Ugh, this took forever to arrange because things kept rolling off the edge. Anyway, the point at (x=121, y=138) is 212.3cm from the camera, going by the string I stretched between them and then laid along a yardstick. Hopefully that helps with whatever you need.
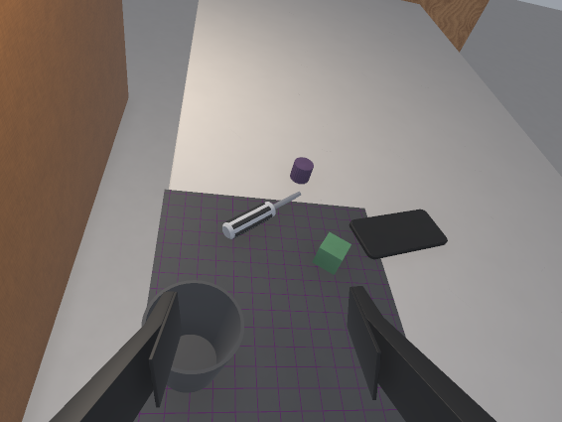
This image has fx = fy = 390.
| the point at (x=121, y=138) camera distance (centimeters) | 212.3 |
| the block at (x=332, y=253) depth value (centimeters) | 65.5 |
